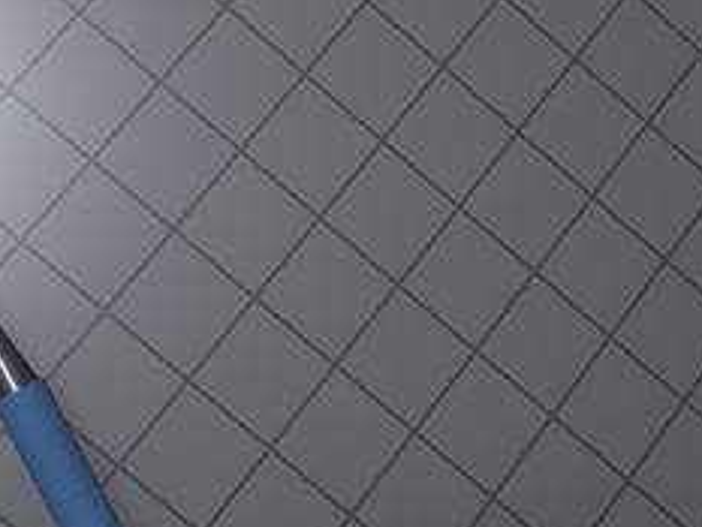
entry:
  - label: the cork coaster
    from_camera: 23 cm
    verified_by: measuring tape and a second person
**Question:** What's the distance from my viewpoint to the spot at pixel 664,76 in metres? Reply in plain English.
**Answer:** 0.356 metres.

